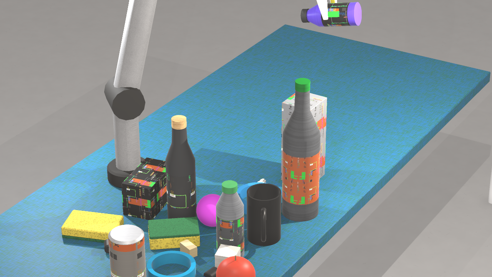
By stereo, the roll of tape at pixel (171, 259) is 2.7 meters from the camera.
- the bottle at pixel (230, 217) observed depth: 2.65 meters
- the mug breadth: 0.08 meters
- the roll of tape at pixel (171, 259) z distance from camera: 2.7 meters
